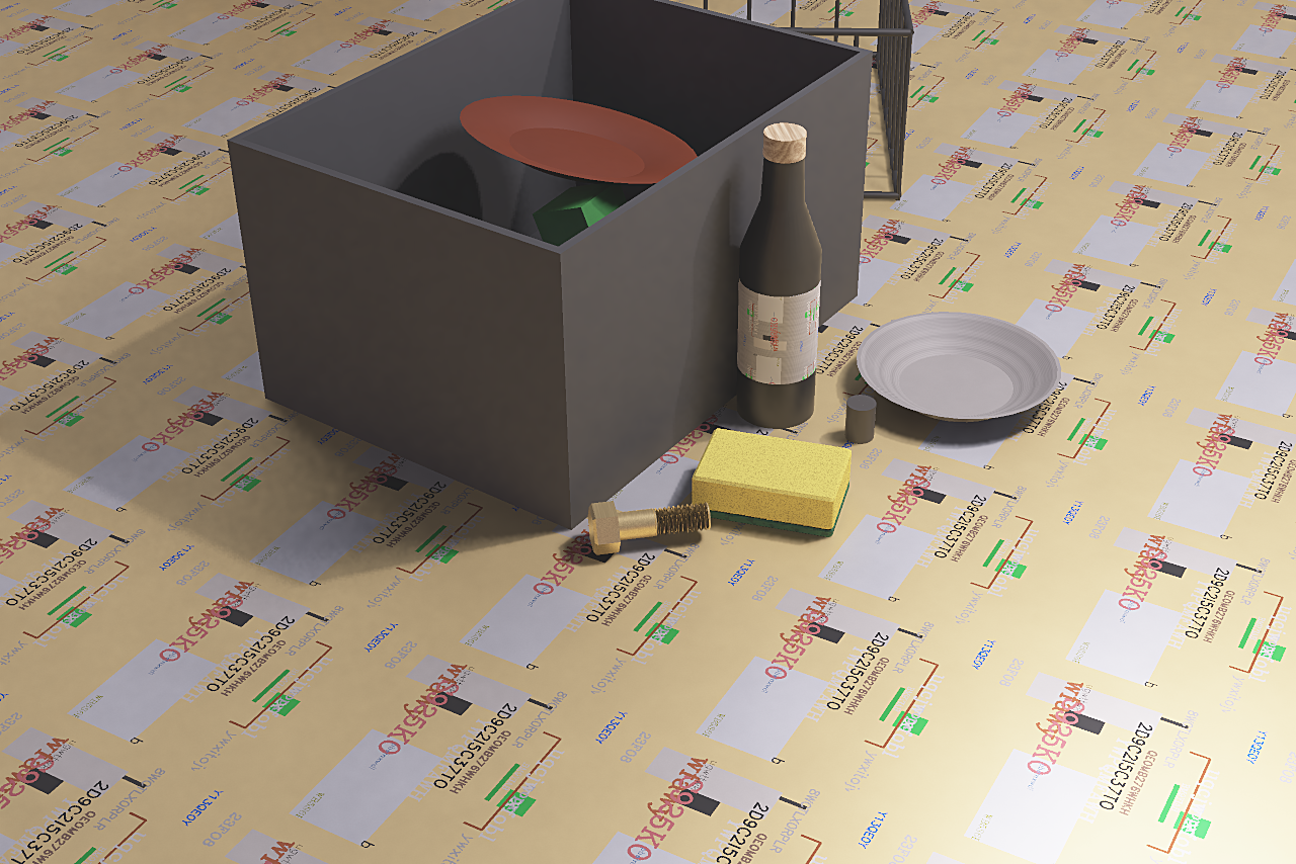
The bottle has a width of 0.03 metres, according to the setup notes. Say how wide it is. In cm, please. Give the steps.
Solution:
Physical size = 3.0 cm (as stated)
No estimate is needed, so the answer is 3.0 cm.
